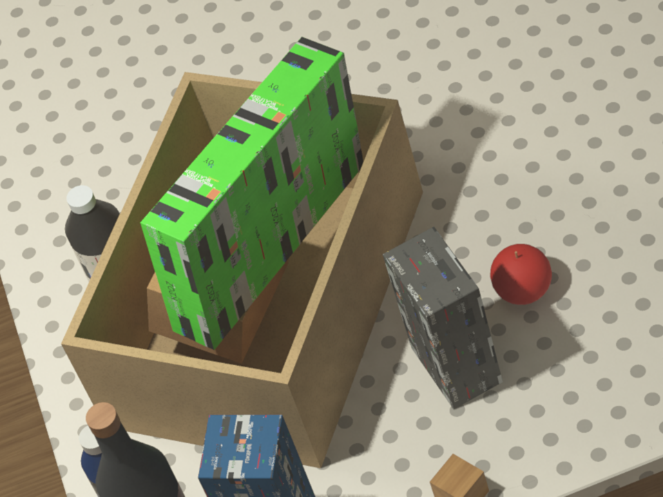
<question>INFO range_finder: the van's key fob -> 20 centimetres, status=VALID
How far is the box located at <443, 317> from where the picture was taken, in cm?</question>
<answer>233 centimetres</answer>
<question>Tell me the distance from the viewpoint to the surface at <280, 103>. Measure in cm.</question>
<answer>236 centimetres</answer>
